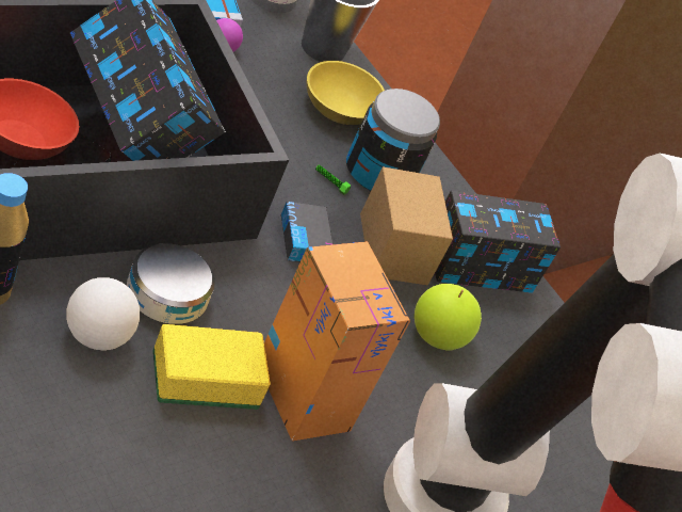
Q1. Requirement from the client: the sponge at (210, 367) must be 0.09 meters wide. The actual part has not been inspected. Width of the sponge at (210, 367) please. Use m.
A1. 0.07 meters

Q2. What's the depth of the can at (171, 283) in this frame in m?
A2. 1.47 meters

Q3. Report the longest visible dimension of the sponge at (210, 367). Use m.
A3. 0.11 meters

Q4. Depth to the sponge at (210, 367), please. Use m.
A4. 1.41 meters

